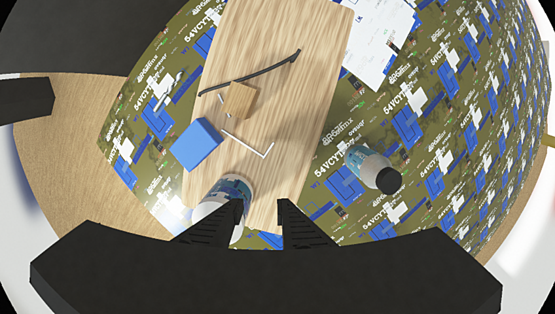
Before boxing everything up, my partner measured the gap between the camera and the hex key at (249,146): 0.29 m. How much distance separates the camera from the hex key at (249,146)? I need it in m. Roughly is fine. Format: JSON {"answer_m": 0.29}
